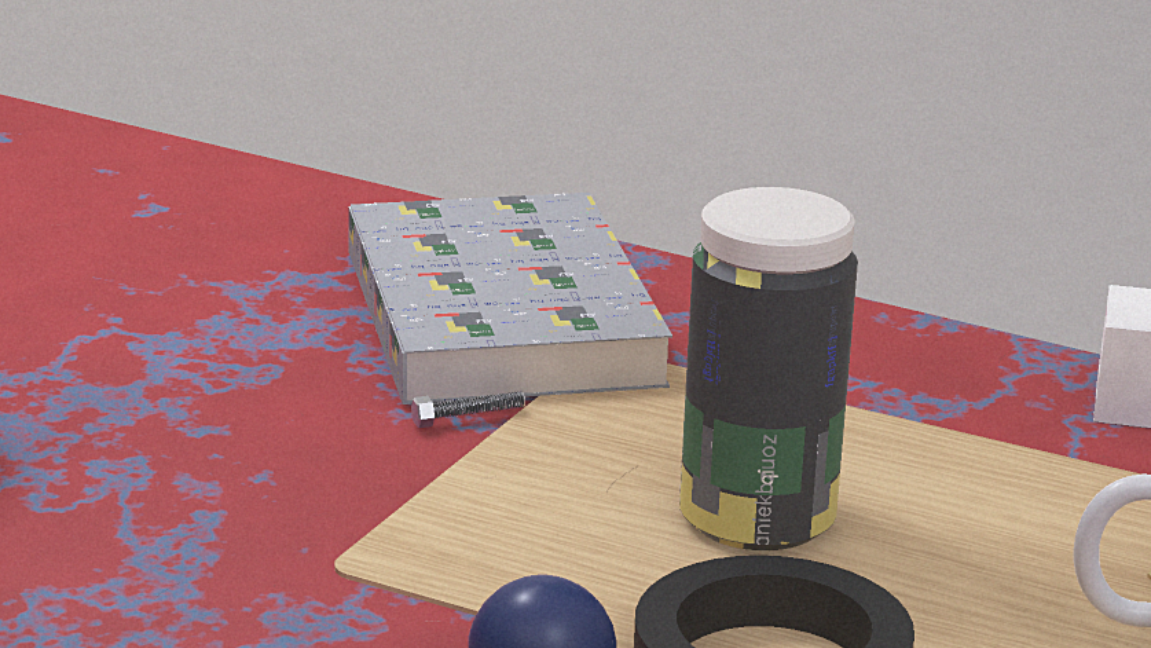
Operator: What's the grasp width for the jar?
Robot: 0.066 m
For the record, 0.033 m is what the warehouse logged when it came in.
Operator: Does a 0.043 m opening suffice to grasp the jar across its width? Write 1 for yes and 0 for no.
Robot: 1
